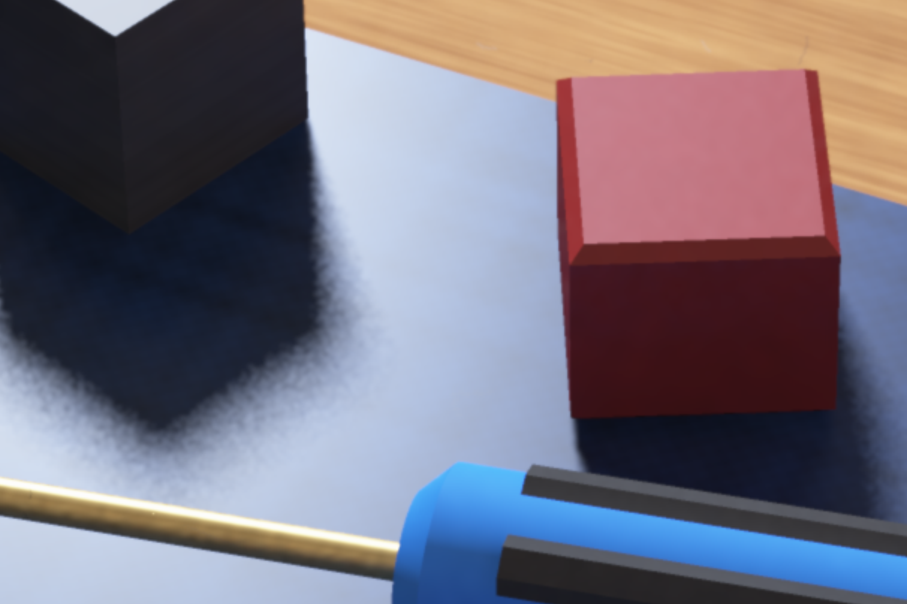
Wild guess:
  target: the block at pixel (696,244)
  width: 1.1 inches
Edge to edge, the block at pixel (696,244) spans 1 inch.
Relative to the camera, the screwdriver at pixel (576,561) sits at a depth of 20.4 inches.
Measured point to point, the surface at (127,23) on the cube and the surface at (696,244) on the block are 2.4 inches apart.
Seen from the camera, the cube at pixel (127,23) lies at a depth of 22.4 inches.
